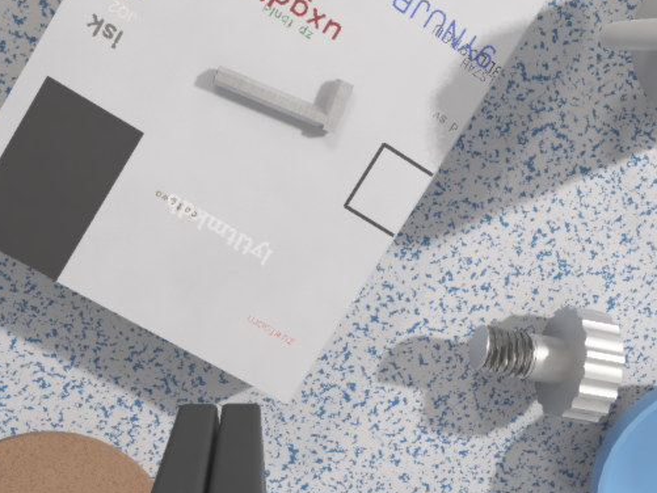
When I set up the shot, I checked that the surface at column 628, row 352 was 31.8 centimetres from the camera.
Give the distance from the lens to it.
In camera coordinates, the surface at column 628, row 352 has a depth of 31.8 centimetres.
